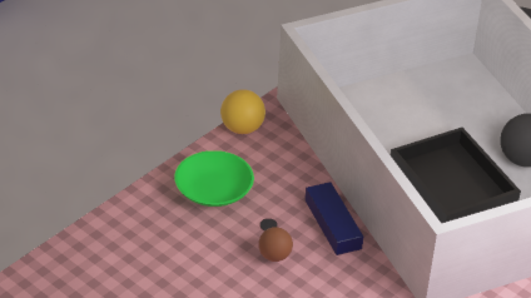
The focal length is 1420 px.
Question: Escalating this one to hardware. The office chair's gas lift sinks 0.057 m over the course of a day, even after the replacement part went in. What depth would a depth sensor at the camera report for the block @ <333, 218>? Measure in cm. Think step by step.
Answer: Real span ≈ 3.8 cm
Edges: (319, 226), (347, 210)
Span in pixels = sqrt((347 - 319)^2 + (226 - 210)^2) = 32 px
Distance from the camera = focal length * real span / span in pixels = 1420 * 3.8 / 32 = 168.6 cm
